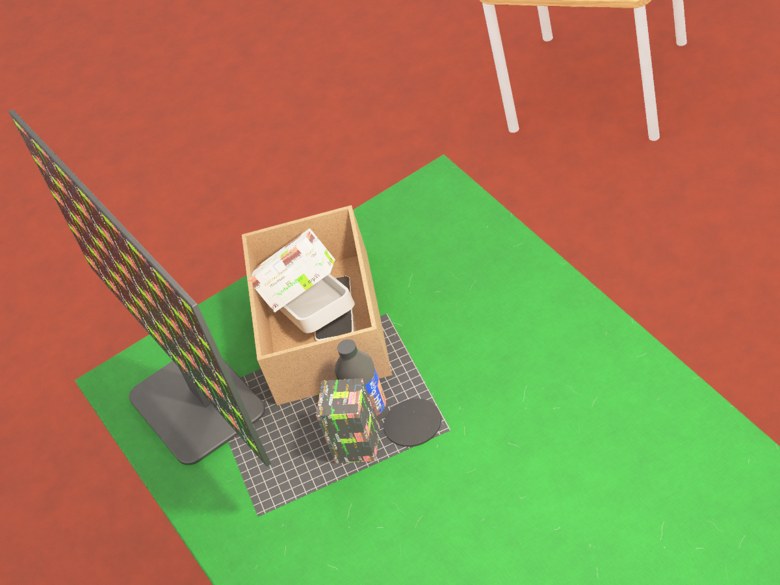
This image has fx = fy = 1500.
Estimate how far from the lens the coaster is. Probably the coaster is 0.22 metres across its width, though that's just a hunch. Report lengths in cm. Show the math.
Physical size ≈ 9.2 cm
Endpoints: (385, 430), (440, 414)
Apparent size = √((440 - 385)² + (430 - 414)²) = 57 px
Depth = focal length · physical size / apparent size = 1500 · 9.2 / 57 = 242.1 cm
